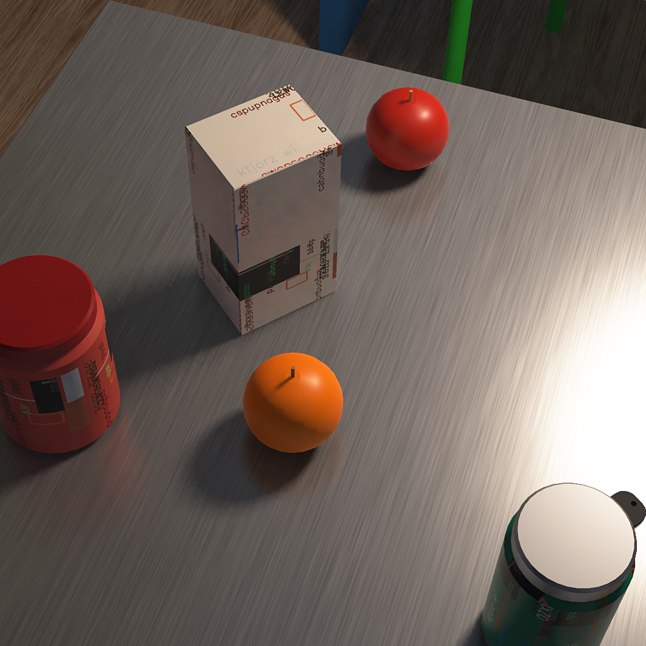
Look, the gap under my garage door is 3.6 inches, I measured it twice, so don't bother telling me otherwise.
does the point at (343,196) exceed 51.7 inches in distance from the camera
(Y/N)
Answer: N
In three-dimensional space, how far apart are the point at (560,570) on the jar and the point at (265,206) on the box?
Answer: 12.4 inches
